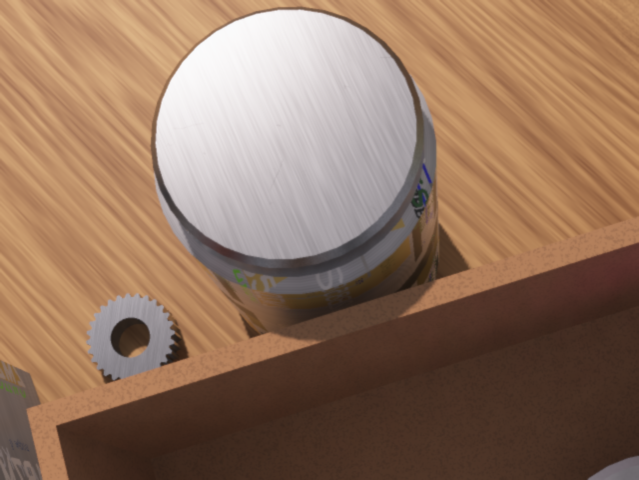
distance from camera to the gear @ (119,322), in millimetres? 470
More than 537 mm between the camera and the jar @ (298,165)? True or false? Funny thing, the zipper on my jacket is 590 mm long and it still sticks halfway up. false
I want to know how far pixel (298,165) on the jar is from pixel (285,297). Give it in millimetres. 41
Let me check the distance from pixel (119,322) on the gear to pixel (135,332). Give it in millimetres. 13
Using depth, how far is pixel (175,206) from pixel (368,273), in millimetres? 58
